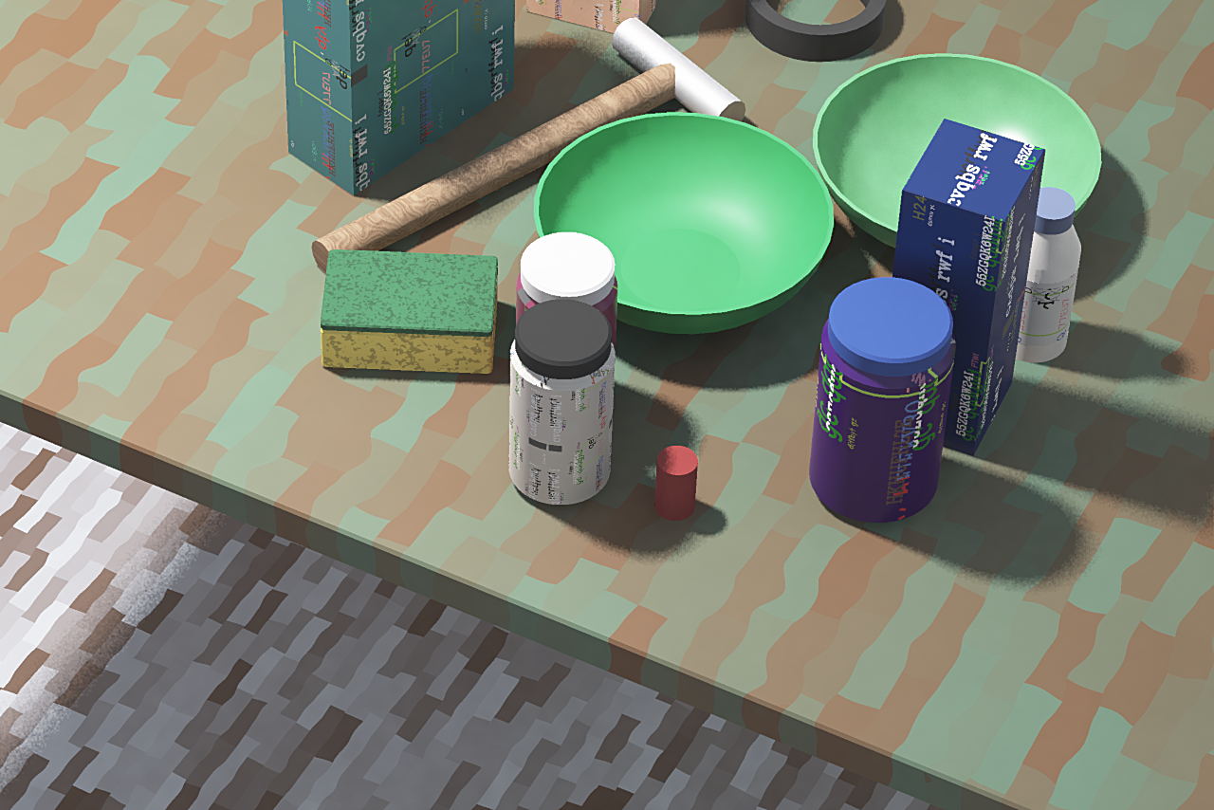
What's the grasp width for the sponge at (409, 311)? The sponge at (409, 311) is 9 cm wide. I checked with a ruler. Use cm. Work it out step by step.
Actual size: about 9.0 cm, as given
Answer: 9.0 cm
